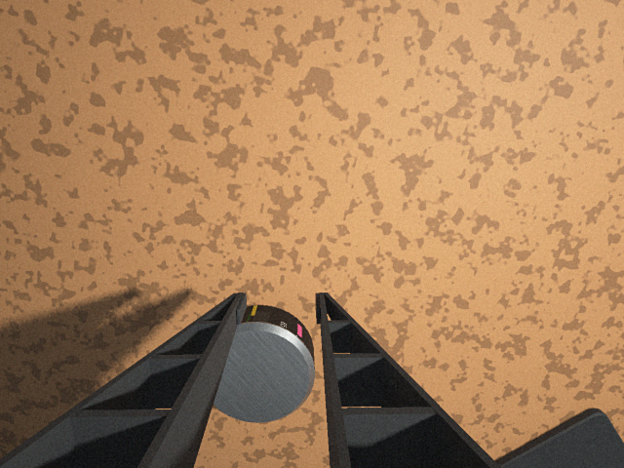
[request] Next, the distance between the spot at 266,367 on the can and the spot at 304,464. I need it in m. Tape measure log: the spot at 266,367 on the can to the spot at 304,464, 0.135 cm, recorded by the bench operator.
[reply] Roughly 0.135 meters. The 0.135 cm figure must have the wrong number or unit.
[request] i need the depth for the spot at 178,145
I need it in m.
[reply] ~0.24 meters.
